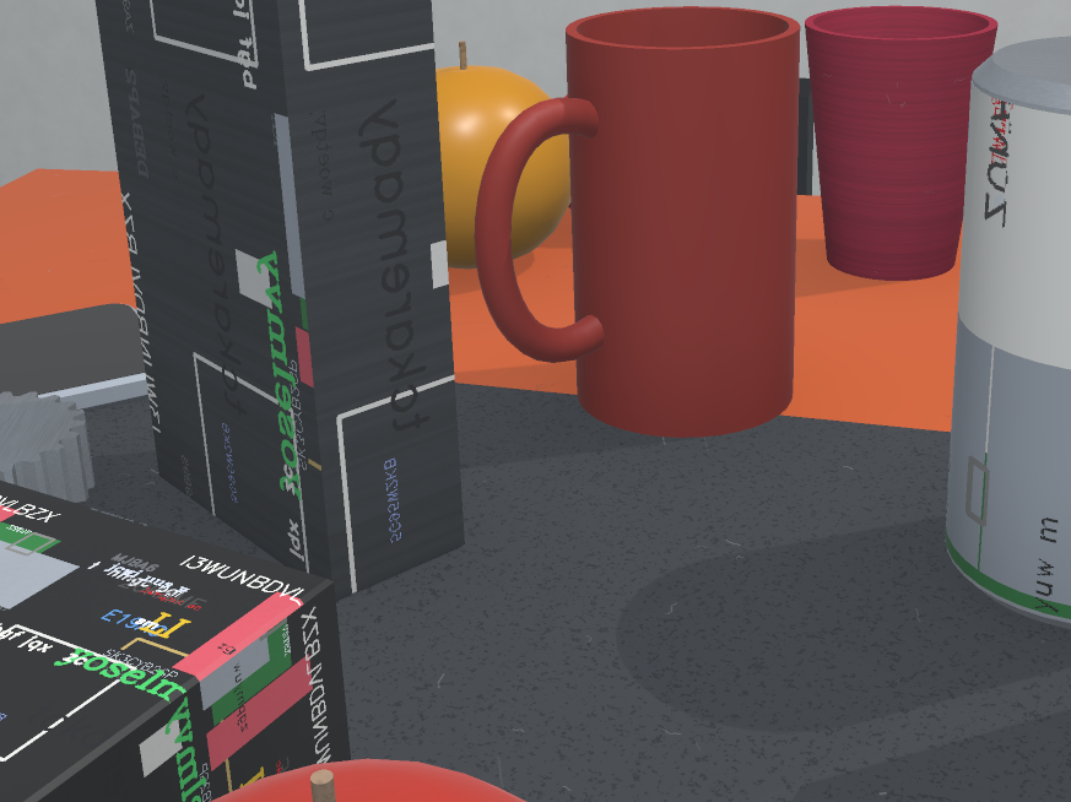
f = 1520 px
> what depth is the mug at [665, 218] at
Approx. 0.413 metres.
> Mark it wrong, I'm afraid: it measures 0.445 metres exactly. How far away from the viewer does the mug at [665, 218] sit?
0.445 metres.
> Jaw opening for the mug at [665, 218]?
Approx. 0.099 metres.
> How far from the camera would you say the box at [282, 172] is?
Approx. 0.348 metres.
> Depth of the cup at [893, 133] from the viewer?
Approx. 0.572 metres.
